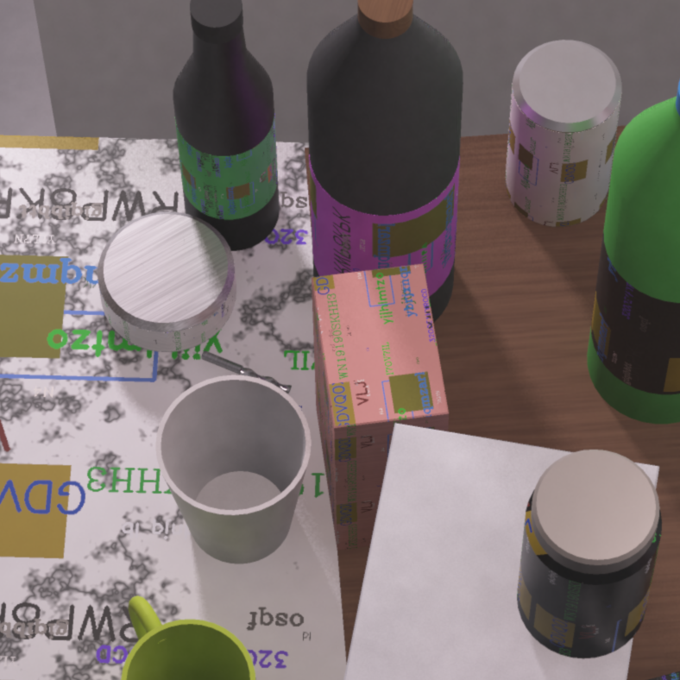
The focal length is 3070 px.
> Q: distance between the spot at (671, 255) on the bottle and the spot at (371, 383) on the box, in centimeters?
Around 18 centimeters.
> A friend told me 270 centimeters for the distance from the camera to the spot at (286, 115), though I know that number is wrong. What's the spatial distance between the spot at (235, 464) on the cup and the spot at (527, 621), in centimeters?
Around 31 centimeters.
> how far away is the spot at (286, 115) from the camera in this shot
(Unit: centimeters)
Around 248 centimeters.
